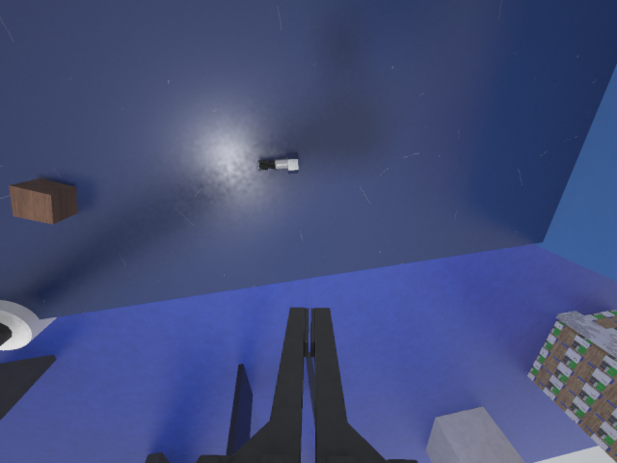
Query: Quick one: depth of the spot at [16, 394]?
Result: The camera is separated from the spot at [16, 394] by 1093 mm.
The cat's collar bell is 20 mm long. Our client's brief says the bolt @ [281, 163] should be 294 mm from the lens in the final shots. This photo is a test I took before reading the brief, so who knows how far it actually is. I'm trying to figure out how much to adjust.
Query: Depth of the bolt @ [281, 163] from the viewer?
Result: Along the camera's viewing axis, the bolt @ [281, 163] is 313 mm out.
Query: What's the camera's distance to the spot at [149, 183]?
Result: The camera is separated from the spot at [149, 183] by 318 mm.
